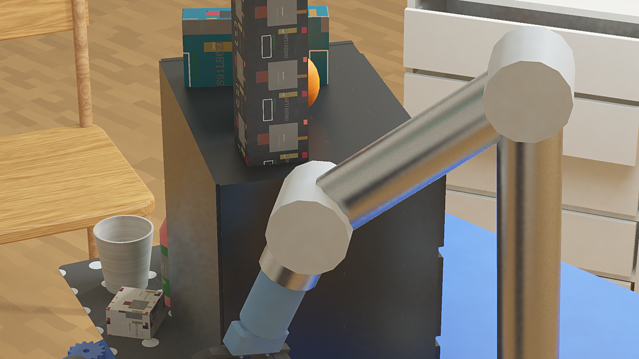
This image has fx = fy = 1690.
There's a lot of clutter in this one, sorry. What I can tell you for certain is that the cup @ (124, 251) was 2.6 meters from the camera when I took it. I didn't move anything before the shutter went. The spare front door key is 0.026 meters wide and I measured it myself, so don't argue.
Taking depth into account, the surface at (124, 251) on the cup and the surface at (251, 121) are 0.6 meters apart.
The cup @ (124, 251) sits 2.6 meters from the camera.
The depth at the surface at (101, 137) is 4 meters.
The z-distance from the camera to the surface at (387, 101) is 2.3 meters.
